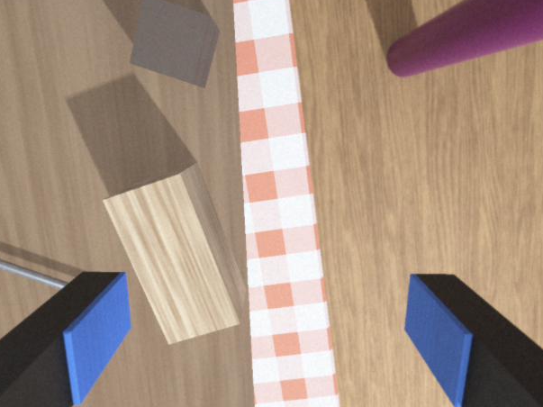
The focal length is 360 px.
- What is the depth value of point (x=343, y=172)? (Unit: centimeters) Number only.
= 92.8
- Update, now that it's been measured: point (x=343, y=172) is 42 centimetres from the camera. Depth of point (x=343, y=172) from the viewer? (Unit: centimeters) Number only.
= 42
